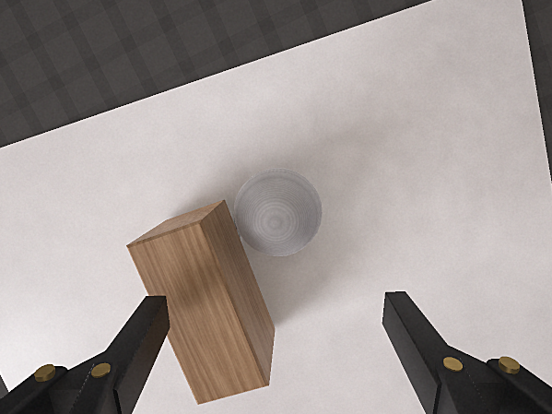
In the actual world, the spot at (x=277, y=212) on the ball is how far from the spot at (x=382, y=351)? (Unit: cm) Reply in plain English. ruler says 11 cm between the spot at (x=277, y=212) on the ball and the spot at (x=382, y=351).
11 cm
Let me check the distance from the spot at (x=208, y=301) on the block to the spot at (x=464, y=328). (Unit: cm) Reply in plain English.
It comes to 13.7 cm.
